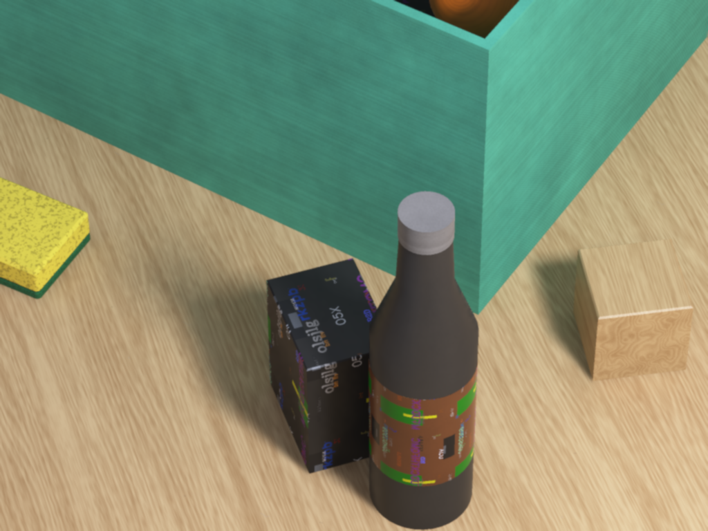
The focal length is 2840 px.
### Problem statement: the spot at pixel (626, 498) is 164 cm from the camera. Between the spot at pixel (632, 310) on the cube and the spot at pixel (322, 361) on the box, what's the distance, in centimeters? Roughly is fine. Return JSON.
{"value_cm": 20}

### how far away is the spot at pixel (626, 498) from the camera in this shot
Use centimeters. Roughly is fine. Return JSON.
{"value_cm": 164}

